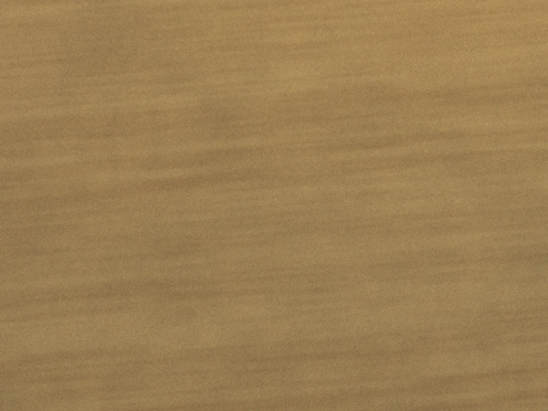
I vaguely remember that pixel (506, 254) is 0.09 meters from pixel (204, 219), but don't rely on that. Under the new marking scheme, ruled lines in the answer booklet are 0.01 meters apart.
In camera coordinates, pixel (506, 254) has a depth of 1.28 meters.
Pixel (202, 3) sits 1.33 meters from the camera.
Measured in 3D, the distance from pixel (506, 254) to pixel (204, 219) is 0.11 meters.
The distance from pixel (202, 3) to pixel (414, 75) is 0.09 meters.
